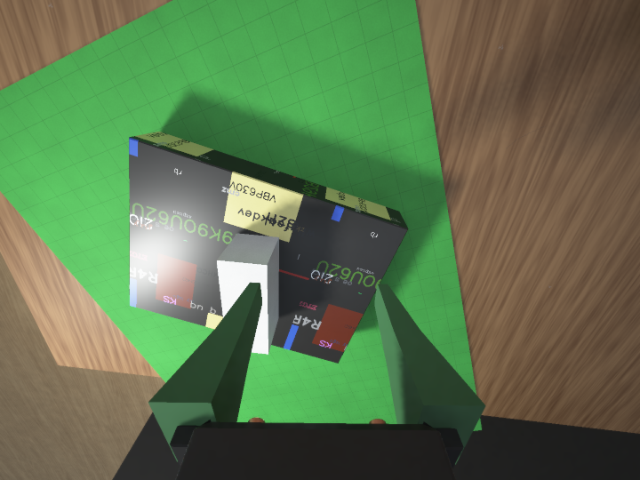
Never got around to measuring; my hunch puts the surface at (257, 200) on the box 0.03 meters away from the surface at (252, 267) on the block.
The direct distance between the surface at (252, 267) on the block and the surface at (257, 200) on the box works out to 0.05 meters.
